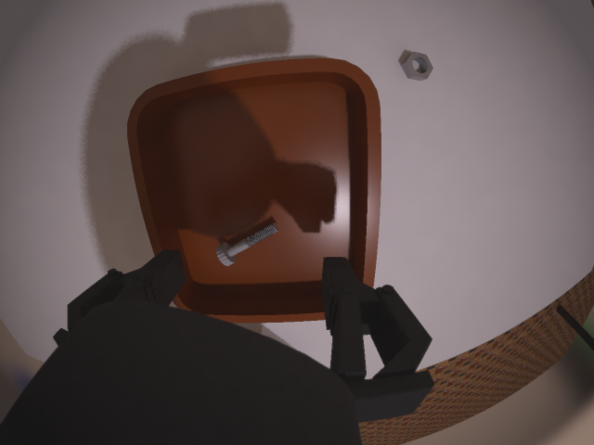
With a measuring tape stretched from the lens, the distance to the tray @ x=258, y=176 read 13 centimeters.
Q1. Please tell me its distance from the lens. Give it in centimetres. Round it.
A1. 13 centimeters

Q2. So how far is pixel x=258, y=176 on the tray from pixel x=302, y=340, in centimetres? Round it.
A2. about 13 centimeters

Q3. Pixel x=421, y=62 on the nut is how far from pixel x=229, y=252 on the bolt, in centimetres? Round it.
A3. about 16 centimeters

